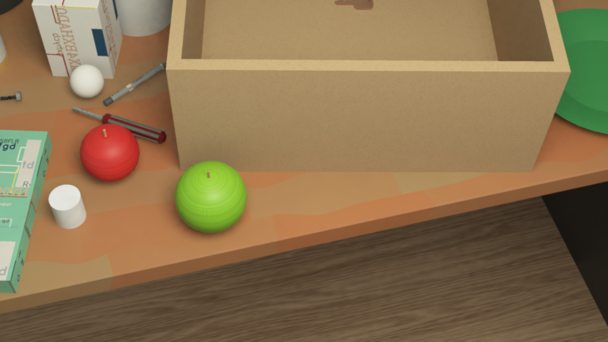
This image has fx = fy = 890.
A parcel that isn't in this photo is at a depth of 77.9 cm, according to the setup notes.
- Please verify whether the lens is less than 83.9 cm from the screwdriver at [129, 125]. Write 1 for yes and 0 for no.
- 0
